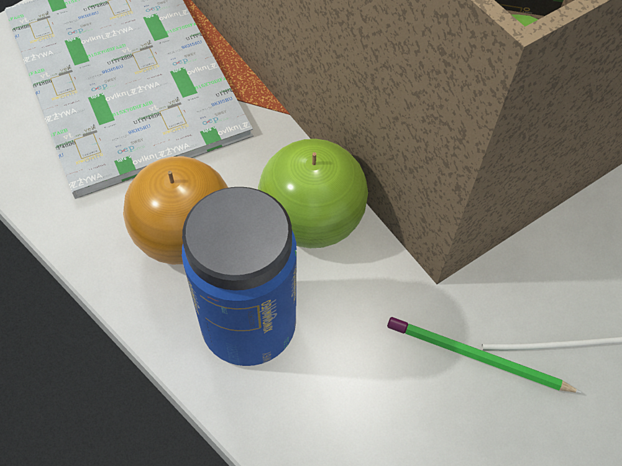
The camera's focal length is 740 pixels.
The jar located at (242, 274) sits 37 cm from the camera.
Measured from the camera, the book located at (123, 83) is 57 cm away.
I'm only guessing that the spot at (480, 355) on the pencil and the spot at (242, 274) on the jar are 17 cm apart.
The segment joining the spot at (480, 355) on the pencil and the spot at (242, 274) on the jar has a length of 18 cm.
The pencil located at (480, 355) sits 46 cm from the camera.
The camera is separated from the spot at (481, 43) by 33 cm.
